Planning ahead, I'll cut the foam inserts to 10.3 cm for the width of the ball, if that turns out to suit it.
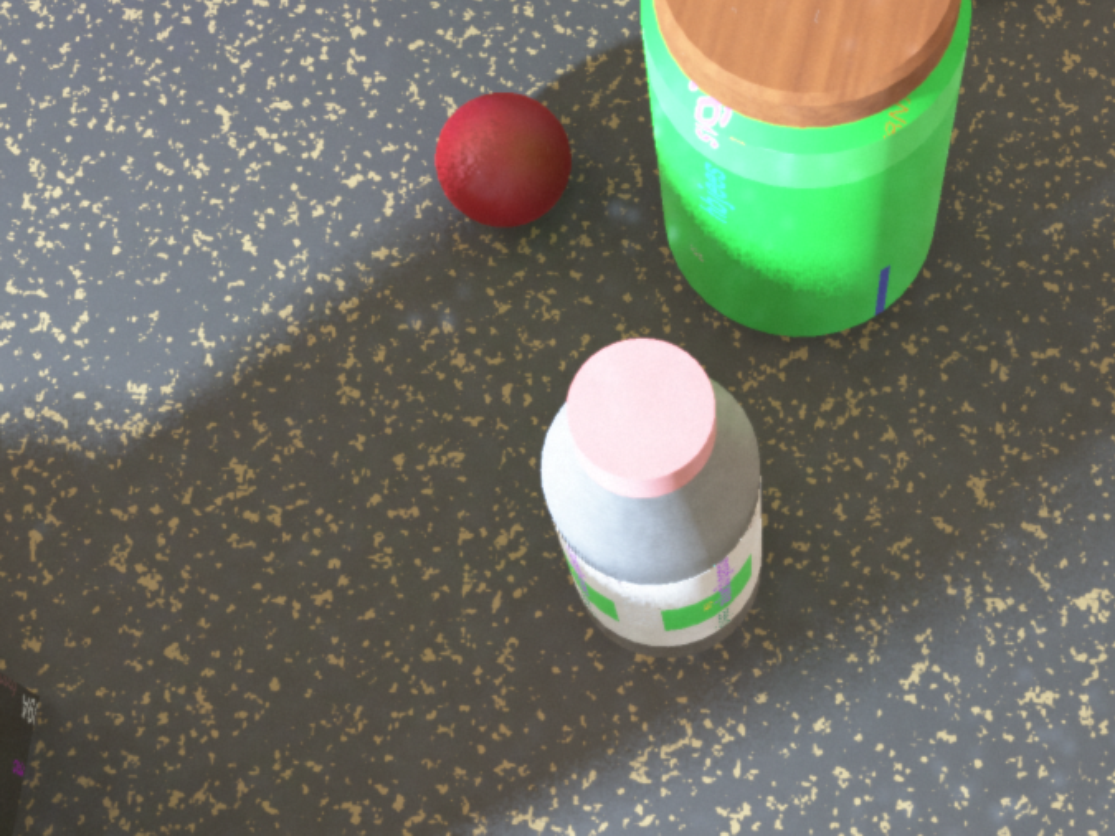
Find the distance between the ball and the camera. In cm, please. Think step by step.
Physical size ~ 3.5 cm
Endpoints: (455, 206), (549, 113)
Size in pixels = sqrt((549 - 455)**2 + (206 - 113)**2) = 132 px
Focal length ~ 2200 px
Distance from the camera = focal length * physical size / size in pixels = 2200 * 3.5 / 132 = 58.3 cm
